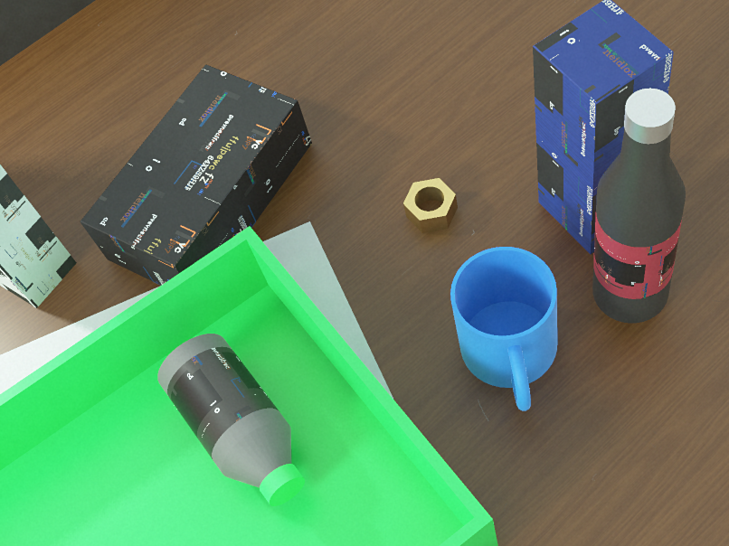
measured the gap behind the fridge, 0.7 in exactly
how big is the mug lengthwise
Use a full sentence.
The true length of the mug, not its pixel size, is 4.3 in.

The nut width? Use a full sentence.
The true width of the nut is 1.7 in.

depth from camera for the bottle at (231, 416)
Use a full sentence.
The camera sees the bottle at (231, 416) at a depth of 30.4 in.

